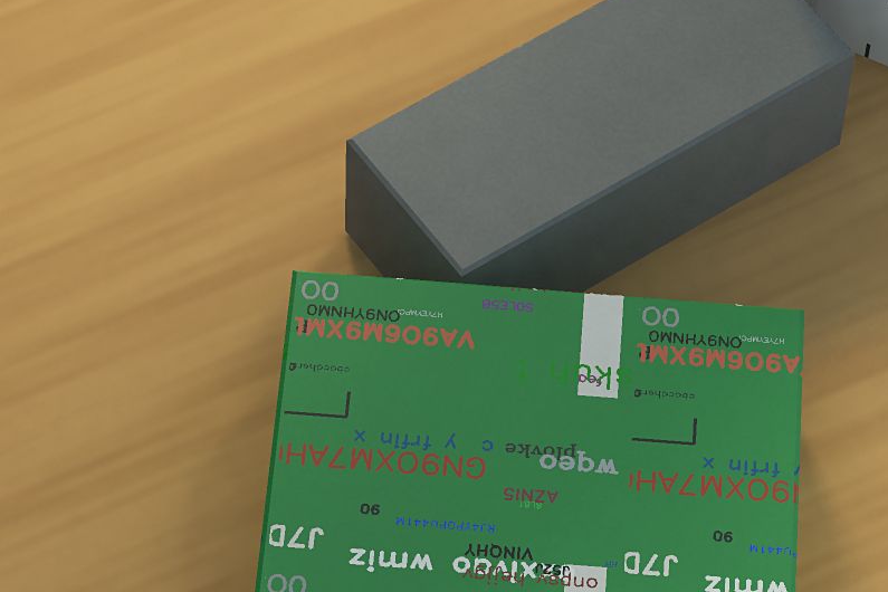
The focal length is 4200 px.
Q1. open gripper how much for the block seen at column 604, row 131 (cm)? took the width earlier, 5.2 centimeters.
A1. 5.2

